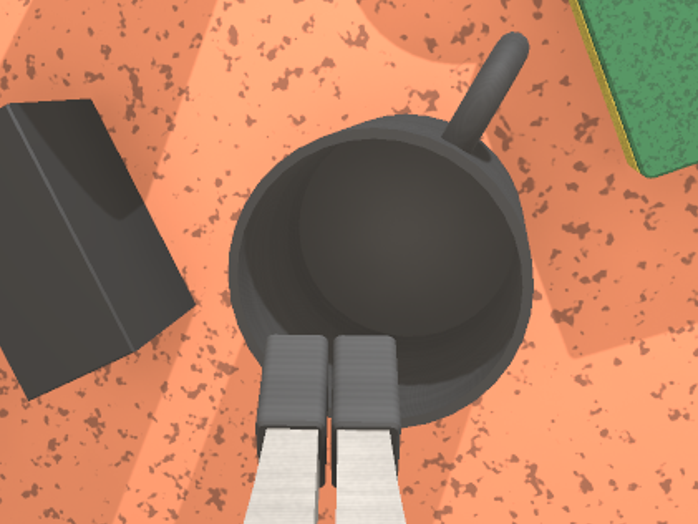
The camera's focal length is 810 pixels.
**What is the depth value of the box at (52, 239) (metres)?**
0.269 metres.

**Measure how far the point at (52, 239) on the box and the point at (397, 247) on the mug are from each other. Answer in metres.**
0.123 metres.

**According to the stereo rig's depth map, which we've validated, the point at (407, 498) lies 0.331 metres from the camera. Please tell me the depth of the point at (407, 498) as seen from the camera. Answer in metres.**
0.331 metres.

